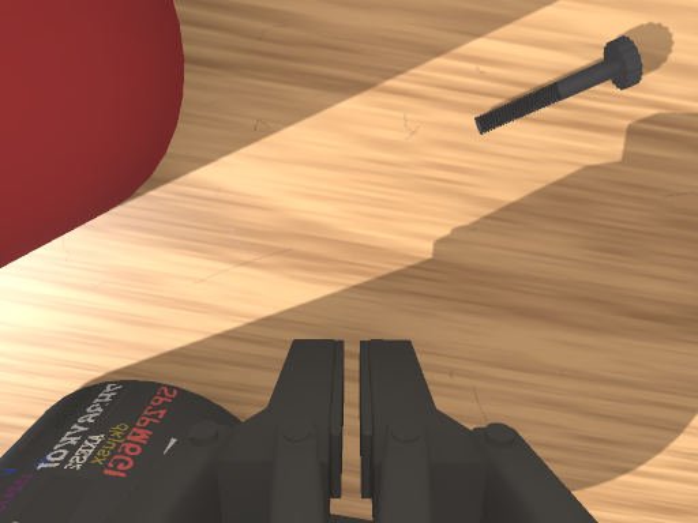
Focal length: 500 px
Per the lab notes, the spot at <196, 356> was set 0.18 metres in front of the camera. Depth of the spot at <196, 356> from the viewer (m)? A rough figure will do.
0.18 metres
